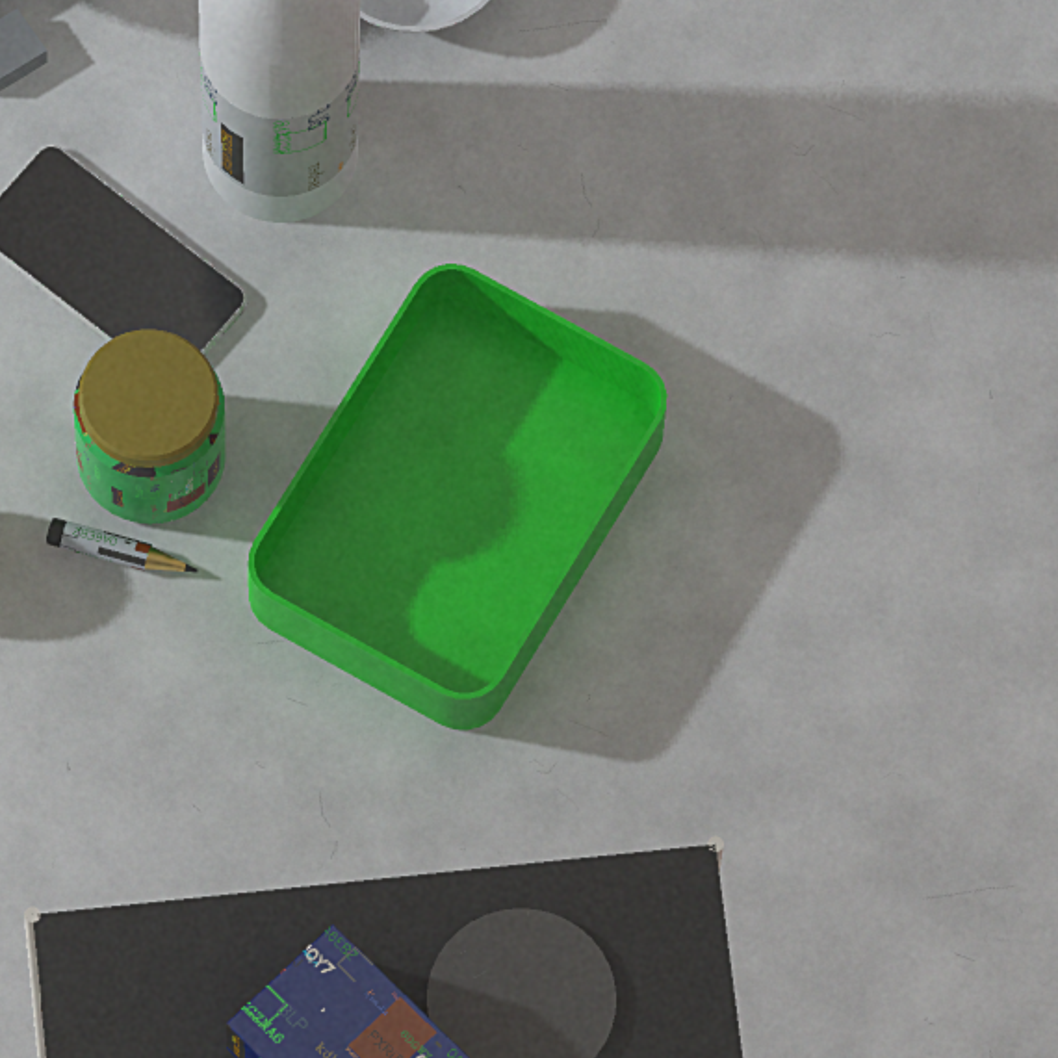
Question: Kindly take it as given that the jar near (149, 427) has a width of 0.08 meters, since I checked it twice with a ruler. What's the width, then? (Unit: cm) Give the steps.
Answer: True size: about 8.0 cm (your figure)
No estimate is needed, so the answer is 8.0 cm.
